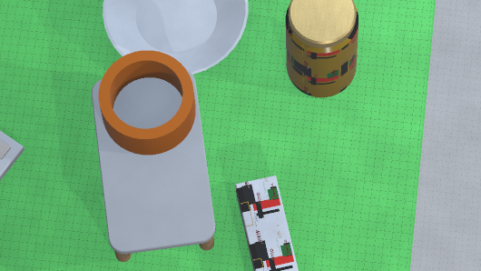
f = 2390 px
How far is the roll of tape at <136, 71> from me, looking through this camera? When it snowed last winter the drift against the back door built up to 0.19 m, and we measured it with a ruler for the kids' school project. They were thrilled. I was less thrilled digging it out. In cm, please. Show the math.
Real span: about 9.7 cm
Endpoints: (101, 110), (193, 94)
Span in the image = sqrt((193 - 101)^2 + (110 - 94)^2) = 93 px
Distance from the camera = focal length * real span / span in the image = 2390 * 9.7 / 93 = 249.3 cm
